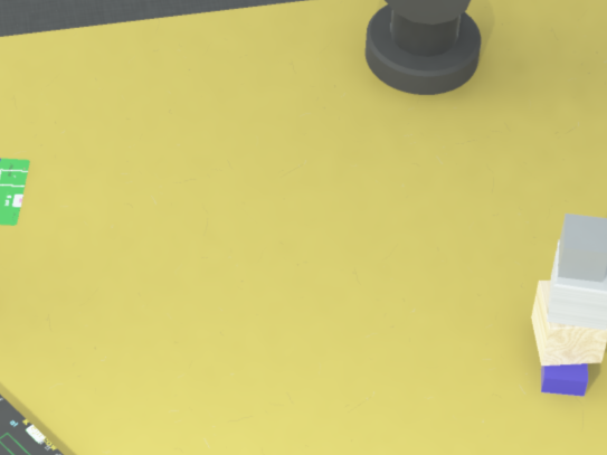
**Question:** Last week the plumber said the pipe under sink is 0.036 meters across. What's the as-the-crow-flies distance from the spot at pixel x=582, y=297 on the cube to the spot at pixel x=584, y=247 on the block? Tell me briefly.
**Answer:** About 0.05 meters.

